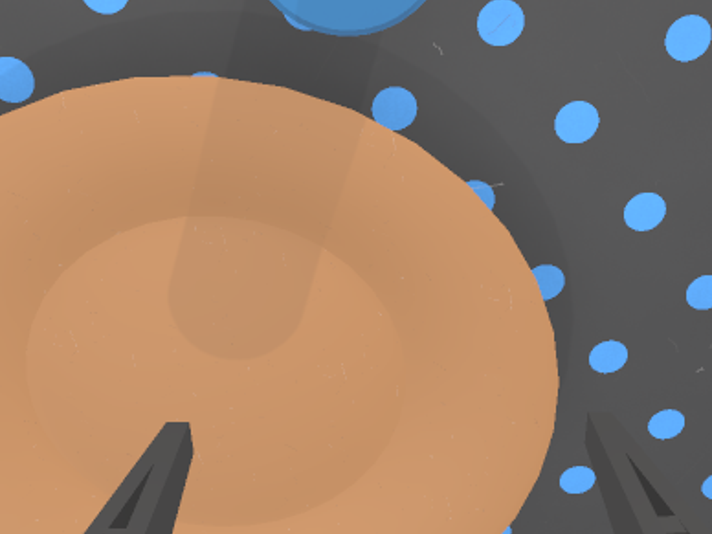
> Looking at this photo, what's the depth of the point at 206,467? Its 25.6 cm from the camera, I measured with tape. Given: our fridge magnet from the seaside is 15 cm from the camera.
25.6 cm
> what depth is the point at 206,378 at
24 cm
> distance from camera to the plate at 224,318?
23 cm
